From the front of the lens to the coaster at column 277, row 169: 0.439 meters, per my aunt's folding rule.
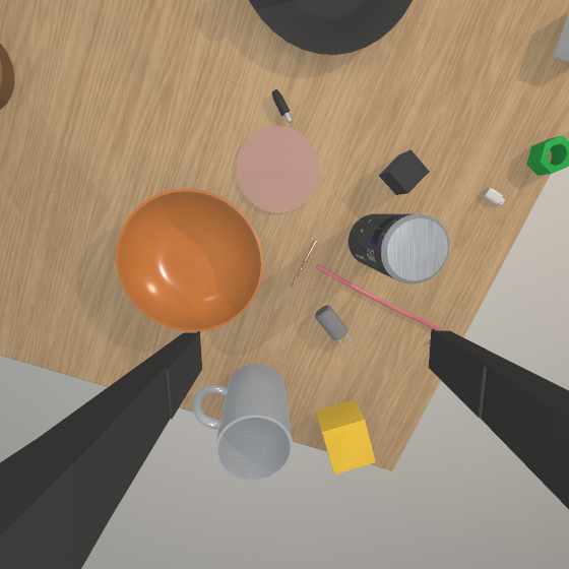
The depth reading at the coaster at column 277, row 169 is 0.439 meters.
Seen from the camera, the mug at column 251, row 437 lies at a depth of 0.471 meters.
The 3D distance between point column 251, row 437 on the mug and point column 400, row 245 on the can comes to 0.349 meters.
